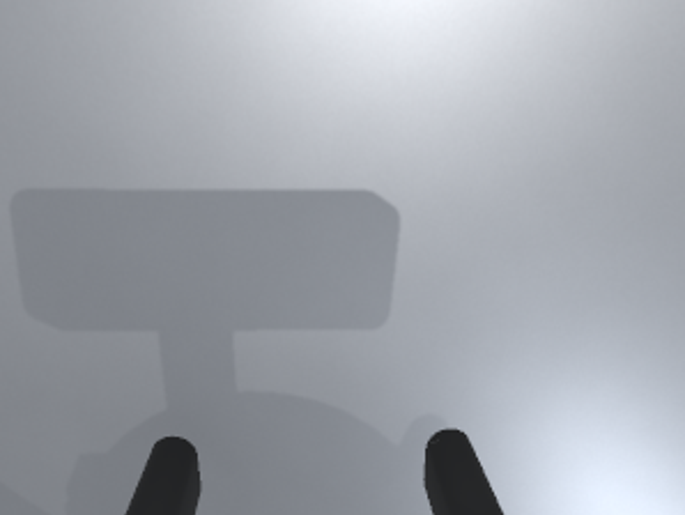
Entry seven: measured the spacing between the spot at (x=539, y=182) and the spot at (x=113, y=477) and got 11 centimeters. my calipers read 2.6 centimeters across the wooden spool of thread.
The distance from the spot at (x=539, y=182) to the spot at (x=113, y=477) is 11 centimeters.
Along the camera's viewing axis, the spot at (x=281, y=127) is 10 centimeters out.
